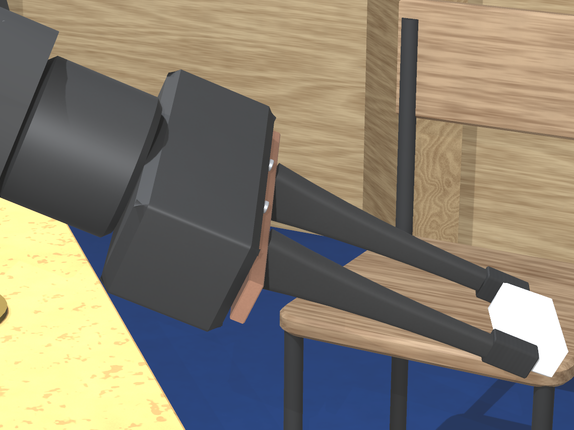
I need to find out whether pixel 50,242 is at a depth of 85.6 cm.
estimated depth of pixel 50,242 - 127.1 cm
